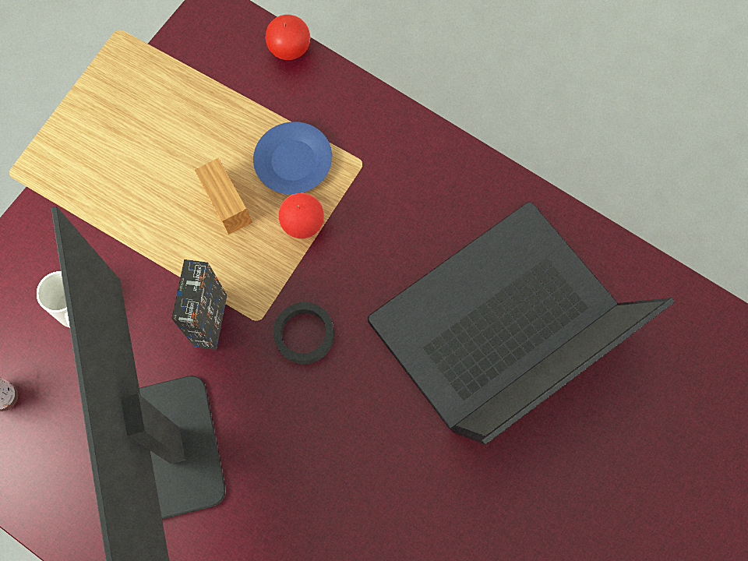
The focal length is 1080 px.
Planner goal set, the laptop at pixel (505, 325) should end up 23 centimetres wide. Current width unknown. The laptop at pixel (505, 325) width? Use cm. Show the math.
Distance from the camera ≈ 179.6 cm
Opposite edges: (417, 387), (583, 262)
Size in the image = √((583 - 417)² + (387 - 262)²) = 208 px
True size = distance from the camera × size in the image / focal length = 179.6 × 208 / 1080 = 34.6 cm
